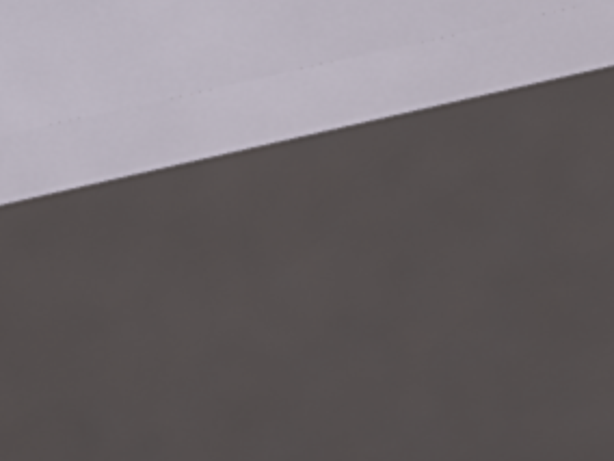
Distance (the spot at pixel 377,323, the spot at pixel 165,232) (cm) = 6.1
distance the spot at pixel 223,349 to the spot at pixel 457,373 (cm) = 5.5
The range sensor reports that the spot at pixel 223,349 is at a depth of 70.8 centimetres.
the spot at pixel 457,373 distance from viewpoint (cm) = 74.1
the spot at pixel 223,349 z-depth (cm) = 70.8
